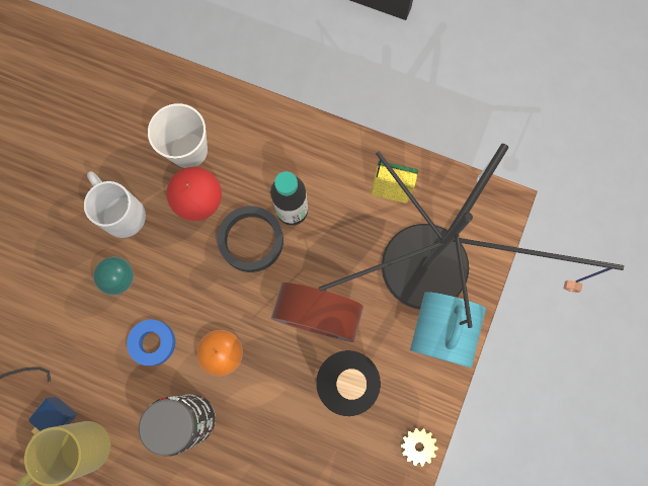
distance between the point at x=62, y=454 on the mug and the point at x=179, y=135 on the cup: 50cm
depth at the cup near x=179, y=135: 100cm
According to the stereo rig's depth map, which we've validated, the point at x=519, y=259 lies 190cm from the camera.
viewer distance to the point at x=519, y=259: 190cm
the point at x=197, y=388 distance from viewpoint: 94cm
